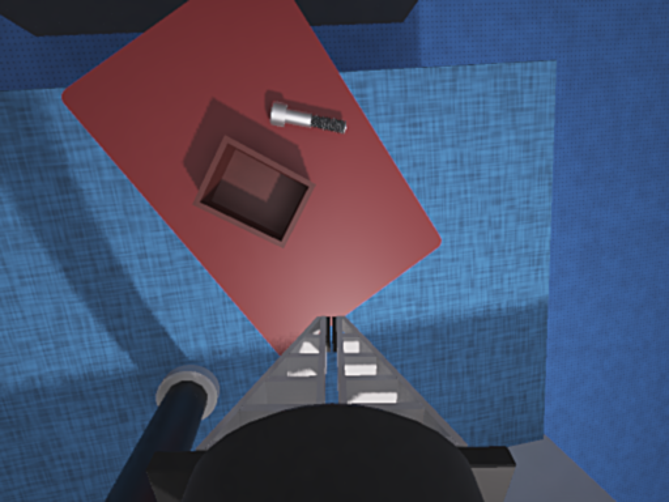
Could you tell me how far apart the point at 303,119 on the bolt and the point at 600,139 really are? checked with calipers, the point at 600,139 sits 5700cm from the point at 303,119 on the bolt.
It looks closer to 139cm, so I'd double-check that 5700cm.
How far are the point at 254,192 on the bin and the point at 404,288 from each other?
Estimated: 29cm.
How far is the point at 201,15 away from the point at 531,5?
The distance is about 125cm.
